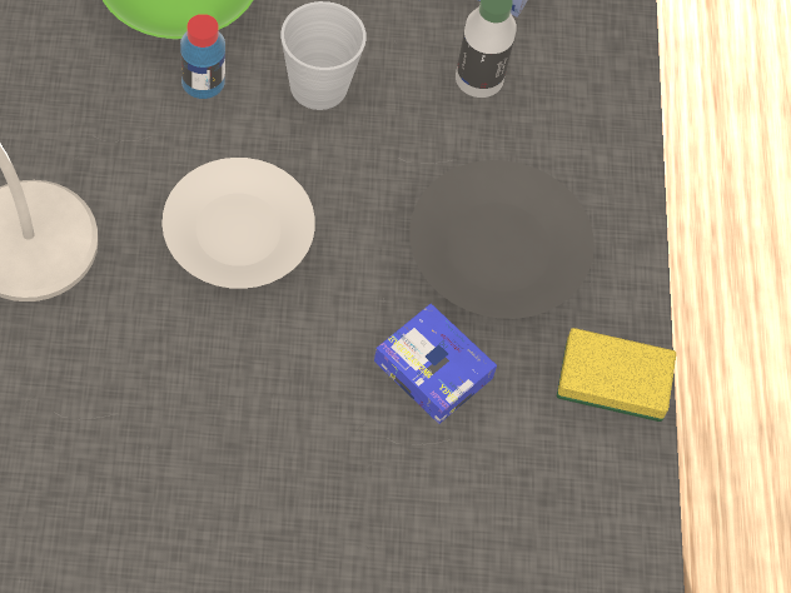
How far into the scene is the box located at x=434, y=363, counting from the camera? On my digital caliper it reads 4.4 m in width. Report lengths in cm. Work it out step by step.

4.4 m can't be right, so I'll go by the picture.
Actual size ≈ 8.9 cm
Edges: (401, 328), (470, 397)
Apparent size = sqrt((470 - 401)^2 + (397 - 328)^2) = 98 px
Focal length ≈ 1760 px
Depth = focal length * actual size / apparent size = 1760 * 8.9 / 98 = 159.8 cm
